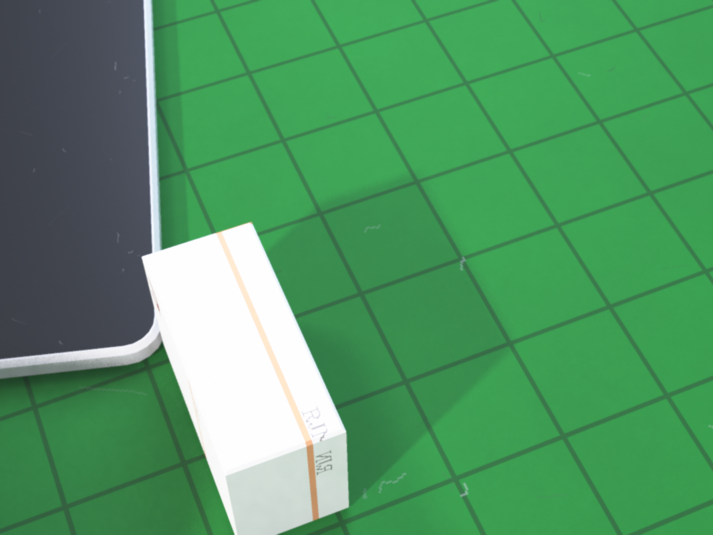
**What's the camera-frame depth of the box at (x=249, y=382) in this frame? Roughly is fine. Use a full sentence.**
In camera coordinates, the box at (x=249, y=382) has a depth of 12 in.

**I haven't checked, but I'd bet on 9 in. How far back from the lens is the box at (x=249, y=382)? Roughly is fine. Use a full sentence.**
The range from the camera to the box at (x=249, y=382) is 12 in.

